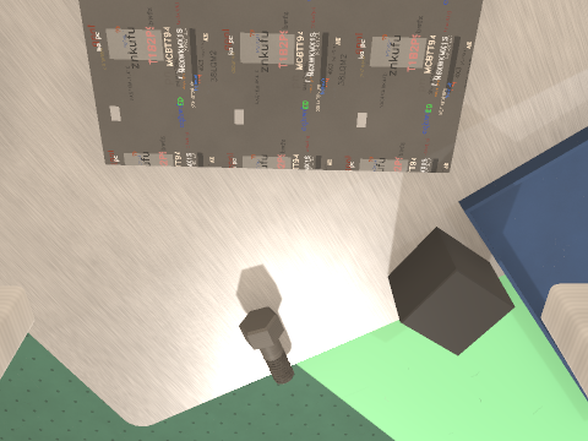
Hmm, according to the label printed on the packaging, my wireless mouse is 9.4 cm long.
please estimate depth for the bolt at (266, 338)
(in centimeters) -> 35.5 cm.
